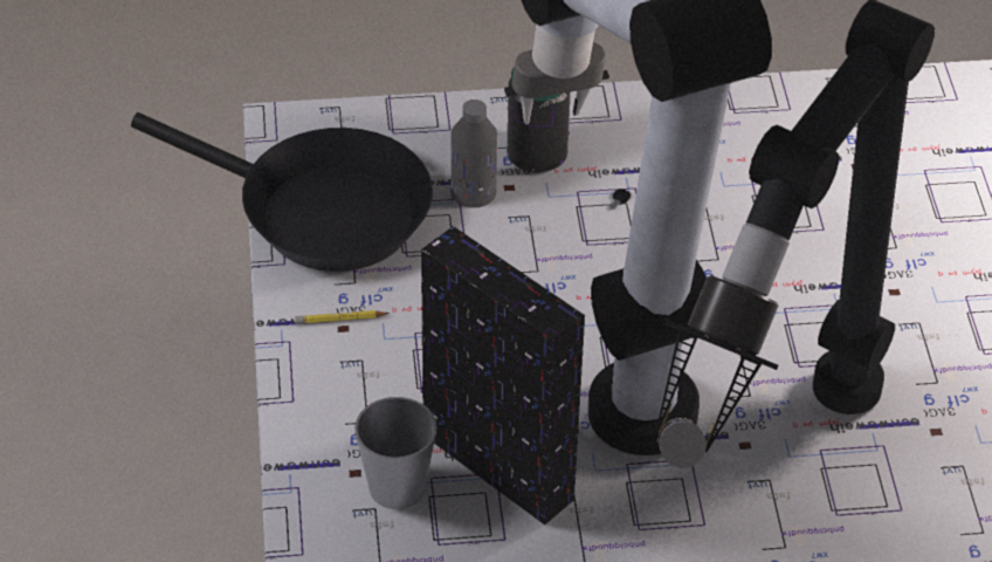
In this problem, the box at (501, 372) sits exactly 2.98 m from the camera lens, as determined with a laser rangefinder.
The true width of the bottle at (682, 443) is 0.05 m.
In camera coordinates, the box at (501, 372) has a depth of 2.98 m.
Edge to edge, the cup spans 0.09 m.
